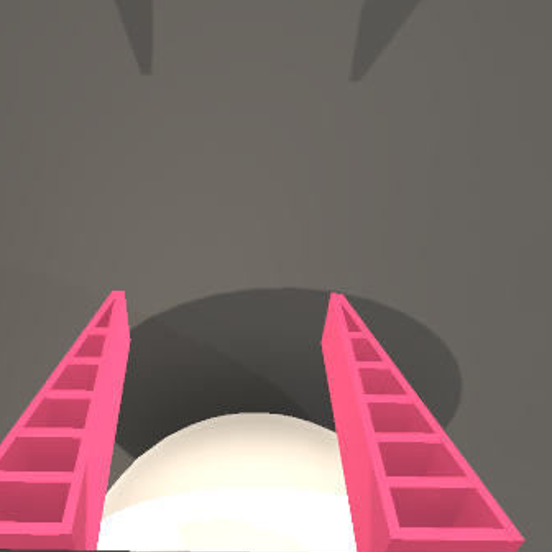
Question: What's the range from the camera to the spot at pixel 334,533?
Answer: 29.2 cm

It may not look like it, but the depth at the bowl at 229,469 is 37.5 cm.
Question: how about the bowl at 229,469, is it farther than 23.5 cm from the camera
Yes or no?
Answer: yes

